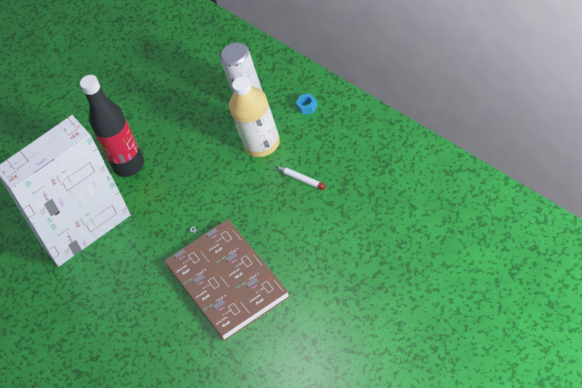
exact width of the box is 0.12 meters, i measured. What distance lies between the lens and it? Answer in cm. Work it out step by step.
Actual size = 12.0 cm (as stated)
Edges: (25, 218), (104, 163)
Apparent size = sqrt((104 - 25)^2 + (218 - 163)^2) = 96 px
Focal length ≈ 1350 px
Depth = focal length * actual size / apparent size = 1350 * 12.0 / 96 = 168.8 cm
